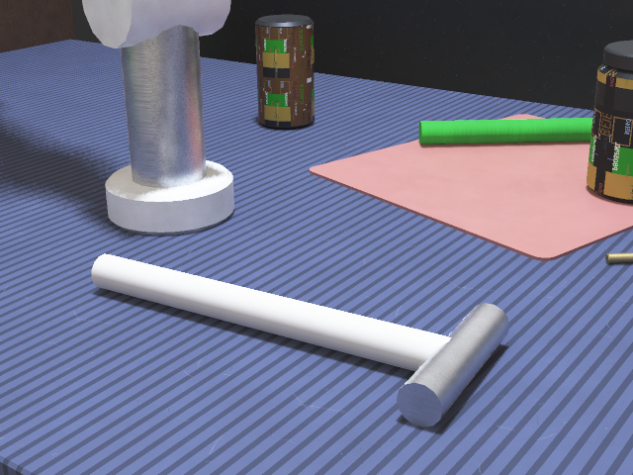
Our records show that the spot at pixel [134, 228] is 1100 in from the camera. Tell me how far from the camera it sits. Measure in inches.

About 30 in, going by the photo. Is 1100 in a typo?

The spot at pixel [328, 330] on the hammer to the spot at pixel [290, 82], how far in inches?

21 in

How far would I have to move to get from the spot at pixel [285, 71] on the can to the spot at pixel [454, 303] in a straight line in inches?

19 in

